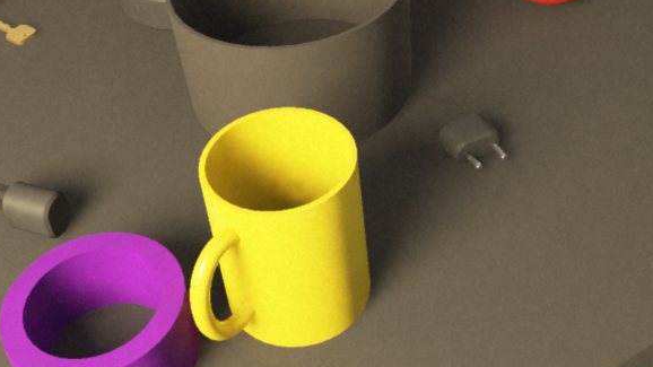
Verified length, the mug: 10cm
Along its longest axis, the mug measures 10cm.
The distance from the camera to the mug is 39.5cm.
